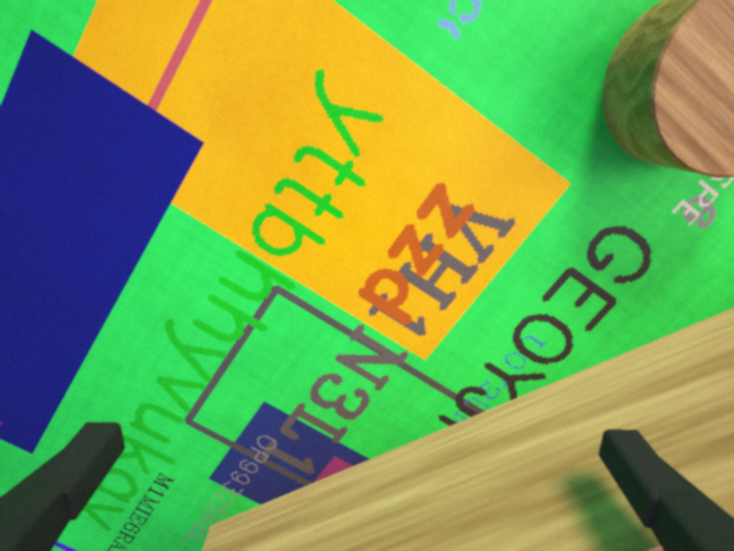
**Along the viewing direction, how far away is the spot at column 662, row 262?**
13 centimeters.

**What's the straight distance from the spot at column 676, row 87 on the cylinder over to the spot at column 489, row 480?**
9.9 centimeters.

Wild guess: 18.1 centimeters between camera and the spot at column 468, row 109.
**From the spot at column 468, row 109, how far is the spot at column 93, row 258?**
10.5 centimeters.

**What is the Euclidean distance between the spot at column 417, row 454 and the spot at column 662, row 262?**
8.8 centimeters.

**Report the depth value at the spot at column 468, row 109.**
11.6 centimeters.

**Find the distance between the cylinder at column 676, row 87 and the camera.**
9.4 centimeters.

